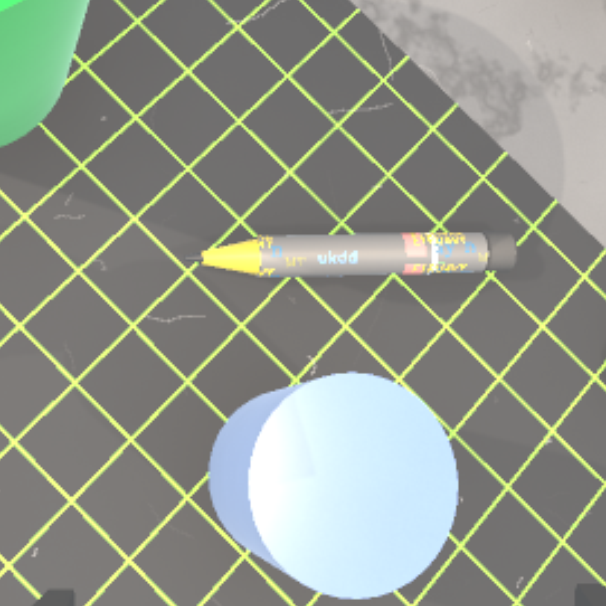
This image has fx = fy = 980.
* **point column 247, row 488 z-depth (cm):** 19.1
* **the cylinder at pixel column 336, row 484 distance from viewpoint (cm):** 19.3
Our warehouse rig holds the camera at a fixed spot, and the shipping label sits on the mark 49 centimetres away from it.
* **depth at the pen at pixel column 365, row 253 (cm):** 25.4
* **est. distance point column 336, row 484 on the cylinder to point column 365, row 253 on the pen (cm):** 7.8
